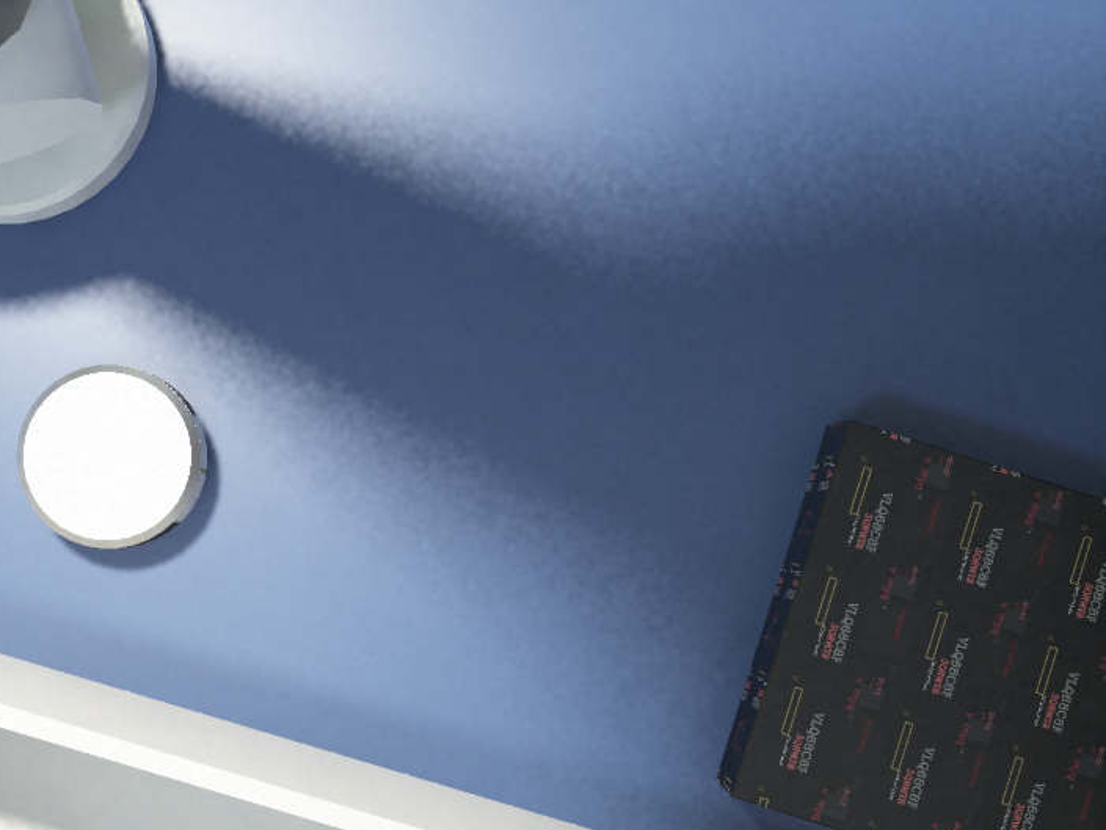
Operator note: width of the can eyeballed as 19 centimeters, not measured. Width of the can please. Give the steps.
Distance ≈ 106.3 cm
Edges: (18, 456), (206, 456)
Apparent size = 206 - 18 = 188 px
Focal length ≈ 2310 px
True size = distance * apparent size / focal length = 106.3 * 188 / 2310 = 8.7 cm
